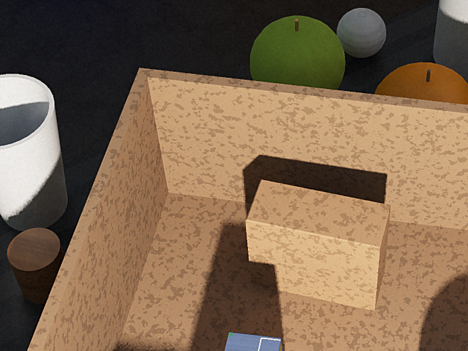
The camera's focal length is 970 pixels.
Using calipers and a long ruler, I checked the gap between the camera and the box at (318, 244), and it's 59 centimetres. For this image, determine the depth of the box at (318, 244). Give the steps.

Depth: about 59.0 cm (from the question)
So the depth is 59.0 cm.
